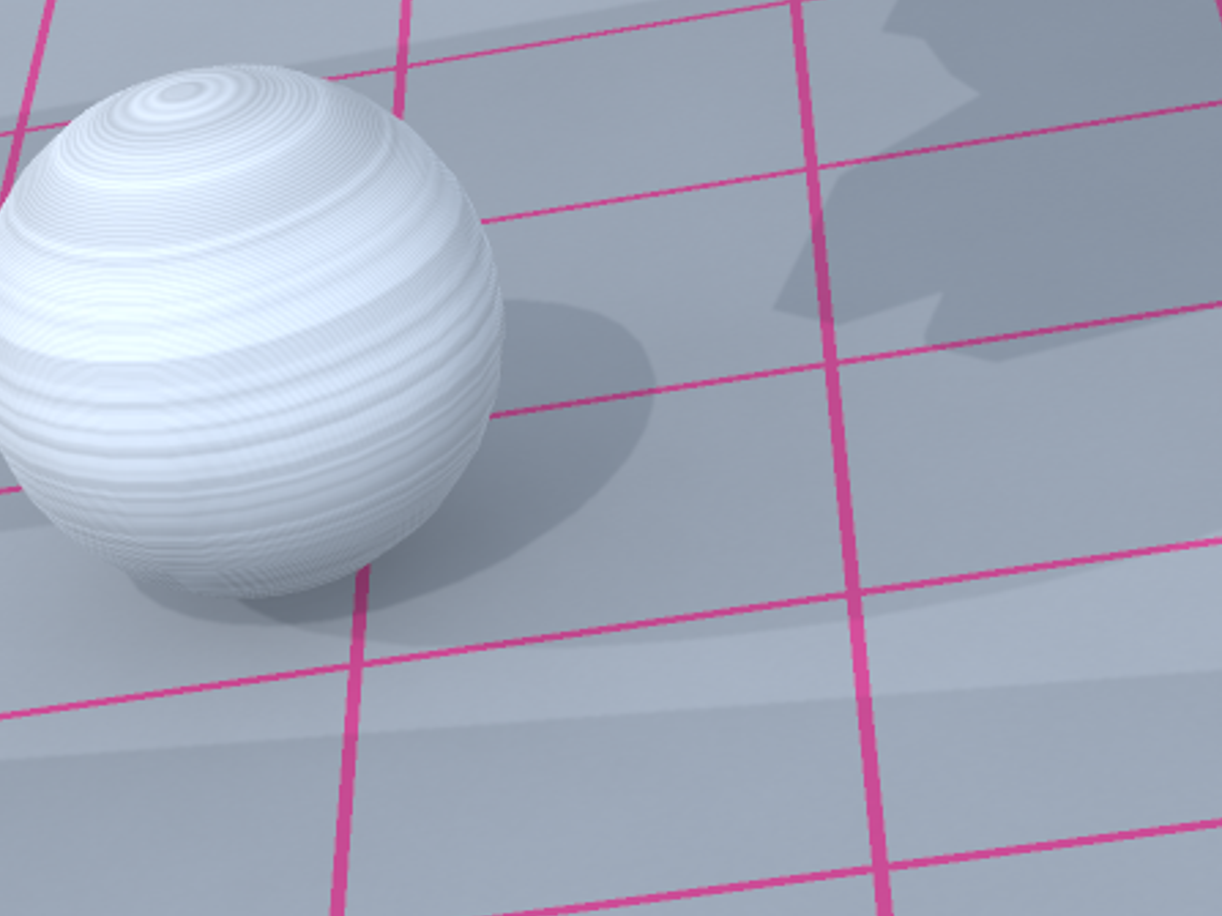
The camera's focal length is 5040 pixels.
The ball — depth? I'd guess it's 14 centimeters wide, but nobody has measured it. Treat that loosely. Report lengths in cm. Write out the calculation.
Real size ~ 3.9 cm
Opposite edges: (50, 143), (425, 518)
Size in the image = sqrt((425 - 50)**2 + (518 - 143)**2) = 530 px
Distance = focal length * real size / size in the image = 5040 * 3.9 / 530 = 37.1 cm
